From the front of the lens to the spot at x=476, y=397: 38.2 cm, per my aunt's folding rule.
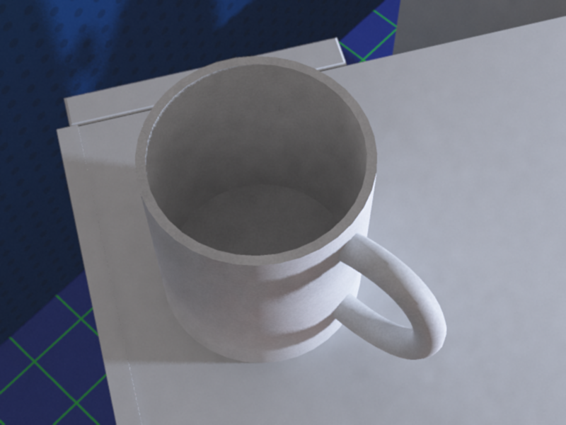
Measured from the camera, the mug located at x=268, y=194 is 41.6 cm away.
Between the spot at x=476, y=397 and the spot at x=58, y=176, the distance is 74.7 cm.
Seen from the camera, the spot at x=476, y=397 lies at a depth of 38.2 cm.
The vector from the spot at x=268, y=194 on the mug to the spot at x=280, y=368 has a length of 7 cm.
